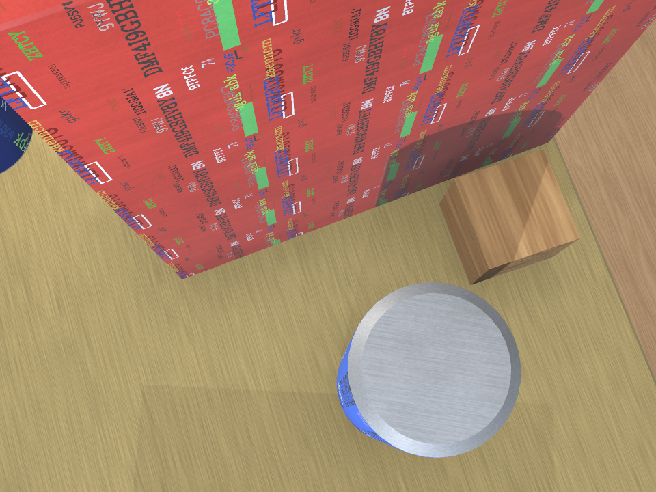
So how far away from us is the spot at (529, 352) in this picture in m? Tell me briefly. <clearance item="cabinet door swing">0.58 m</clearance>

Looks like 0.369 m.

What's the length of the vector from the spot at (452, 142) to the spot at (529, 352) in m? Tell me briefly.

Just about 0.113 m.

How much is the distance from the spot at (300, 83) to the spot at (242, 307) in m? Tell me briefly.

0.182 m or so.

